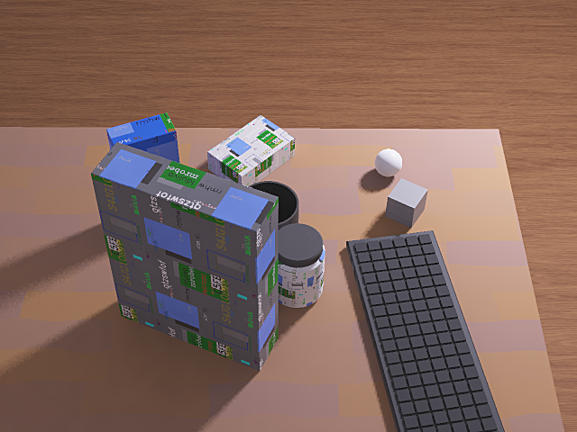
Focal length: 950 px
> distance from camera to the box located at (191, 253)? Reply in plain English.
Looks like 1110 mm.
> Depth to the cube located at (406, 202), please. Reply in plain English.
Roughly 1379 mm from the viewpoint.
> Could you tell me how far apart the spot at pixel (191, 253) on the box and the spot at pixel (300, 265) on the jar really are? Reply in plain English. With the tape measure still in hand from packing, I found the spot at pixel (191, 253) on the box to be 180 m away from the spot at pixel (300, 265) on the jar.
Roughly 180 mm. The 180 m figure must have the wrong number or unit.
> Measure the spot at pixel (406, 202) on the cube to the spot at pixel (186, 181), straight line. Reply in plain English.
About 420 mm, straight-line.
